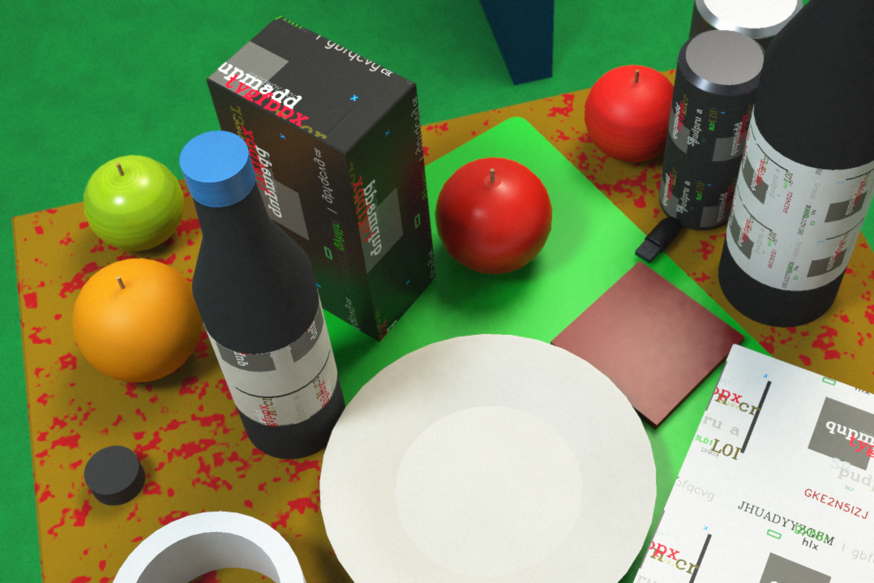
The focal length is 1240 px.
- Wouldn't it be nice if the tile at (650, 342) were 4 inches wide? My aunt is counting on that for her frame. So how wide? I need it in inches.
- ~3 inches
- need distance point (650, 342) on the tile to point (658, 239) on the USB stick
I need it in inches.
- ~3 inches
